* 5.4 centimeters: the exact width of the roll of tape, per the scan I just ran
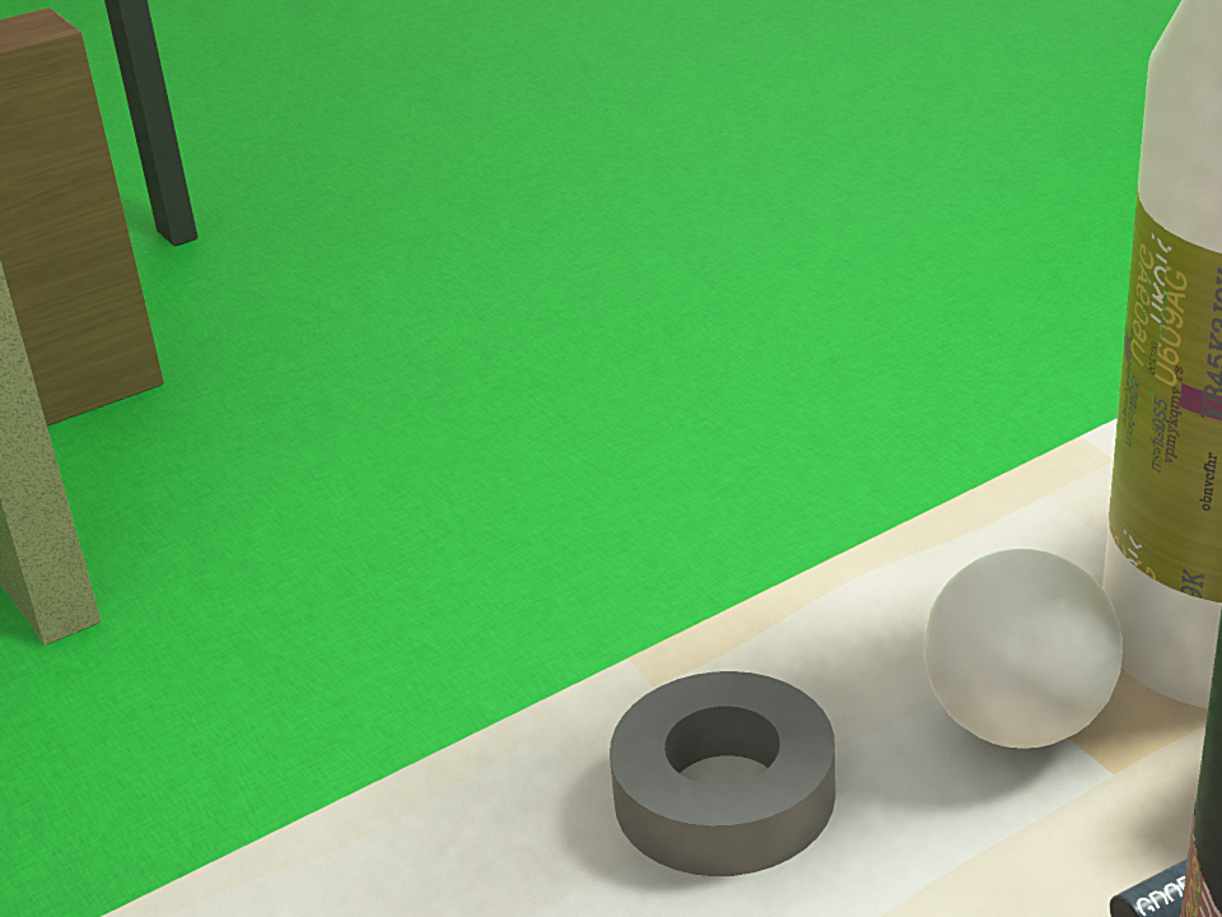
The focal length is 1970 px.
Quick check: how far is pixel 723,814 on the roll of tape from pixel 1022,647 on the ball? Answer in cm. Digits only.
8.2
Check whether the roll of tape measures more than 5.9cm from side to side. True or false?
false
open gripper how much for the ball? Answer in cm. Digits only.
4.9
